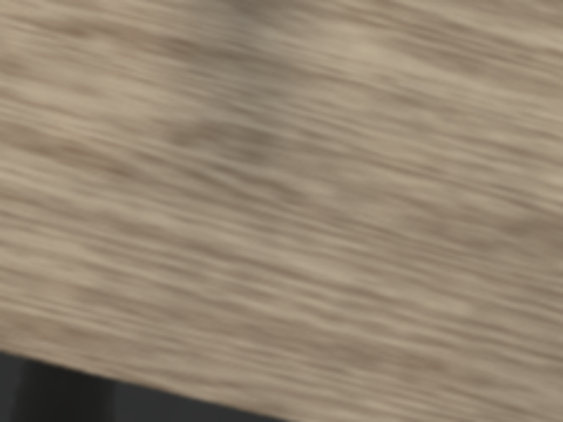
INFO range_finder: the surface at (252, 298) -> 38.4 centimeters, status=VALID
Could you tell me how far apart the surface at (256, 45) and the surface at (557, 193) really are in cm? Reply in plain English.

I get 12 centimetres.

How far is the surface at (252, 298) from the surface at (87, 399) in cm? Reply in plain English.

Straight line: 38.9 centimetres.

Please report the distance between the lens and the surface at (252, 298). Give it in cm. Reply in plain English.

That's 38.4 centimetres.

